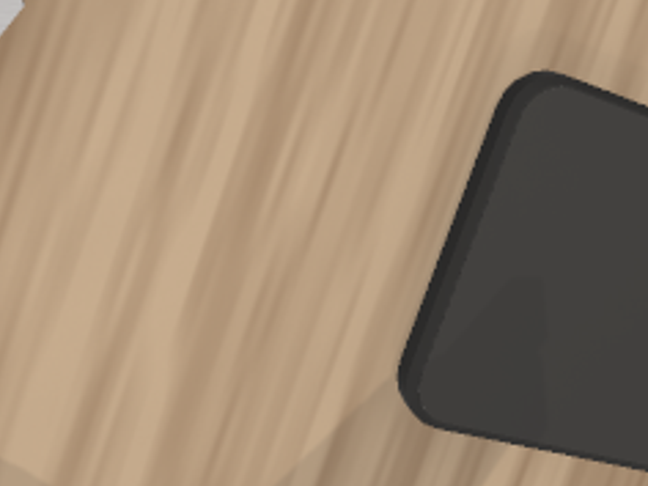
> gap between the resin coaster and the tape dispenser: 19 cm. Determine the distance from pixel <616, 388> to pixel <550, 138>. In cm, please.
5.4 centimeters.
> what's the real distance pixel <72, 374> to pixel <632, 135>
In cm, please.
10.6 centimeters.
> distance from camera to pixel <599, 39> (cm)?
19.8 centimeters.
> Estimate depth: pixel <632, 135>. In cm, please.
19.6 centimeters.
